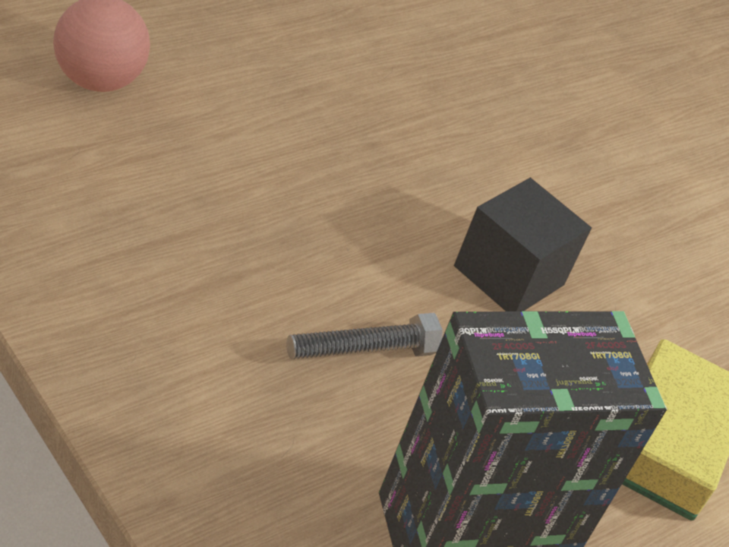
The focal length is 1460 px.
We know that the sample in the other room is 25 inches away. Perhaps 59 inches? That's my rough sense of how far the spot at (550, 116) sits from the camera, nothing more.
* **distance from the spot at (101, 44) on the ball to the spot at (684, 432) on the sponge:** 18 inches
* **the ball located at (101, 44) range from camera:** 39 inches
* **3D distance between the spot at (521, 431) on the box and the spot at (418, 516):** 4 inches
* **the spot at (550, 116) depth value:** 45 inches
